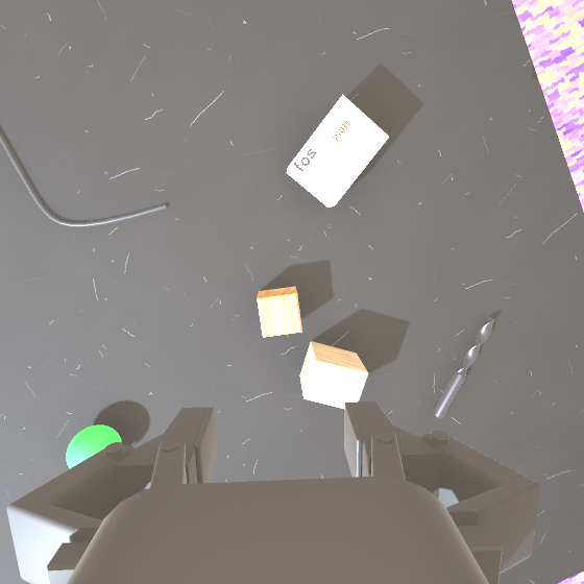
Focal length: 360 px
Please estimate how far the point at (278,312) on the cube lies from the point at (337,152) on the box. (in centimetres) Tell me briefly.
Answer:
12.7 centimeters or so.
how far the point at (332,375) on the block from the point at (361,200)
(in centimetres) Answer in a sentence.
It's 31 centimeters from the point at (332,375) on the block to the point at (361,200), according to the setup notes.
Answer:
No need to estimate: it's 31 centimeters.
